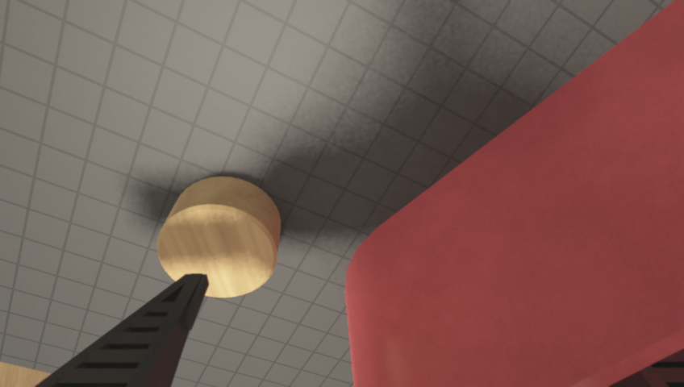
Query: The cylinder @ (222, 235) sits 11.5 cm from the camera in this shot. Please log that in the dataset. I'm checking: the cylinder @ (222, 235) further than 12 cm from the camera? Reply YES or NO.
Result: NO
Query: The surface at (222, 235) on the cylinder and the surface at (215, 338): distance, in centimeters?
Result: 6.6
